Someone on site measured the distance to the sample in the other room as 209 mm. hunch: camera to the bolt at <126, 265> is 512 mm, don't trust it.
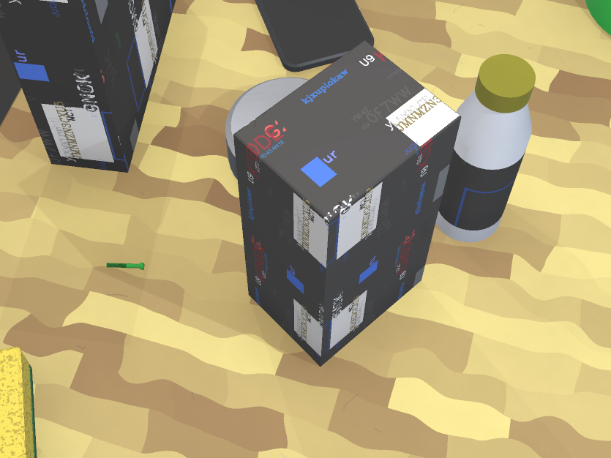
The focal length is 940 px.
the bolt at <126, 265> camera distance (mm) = 595
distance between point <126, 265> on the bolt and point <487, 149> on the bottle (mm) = 236
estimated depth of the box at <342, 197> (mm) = 427
